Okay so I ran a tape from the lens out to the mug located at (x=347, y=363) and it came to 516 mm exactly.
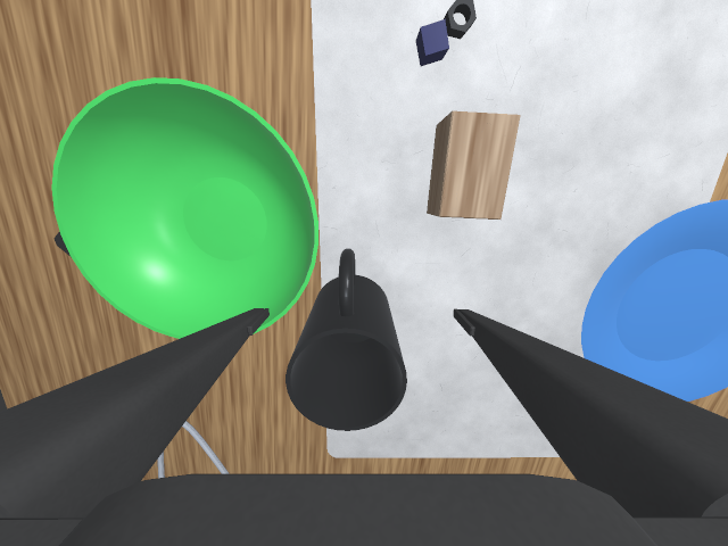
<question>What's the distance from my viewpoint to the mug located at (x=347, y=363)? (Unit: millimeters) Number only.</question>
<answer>516</answer>
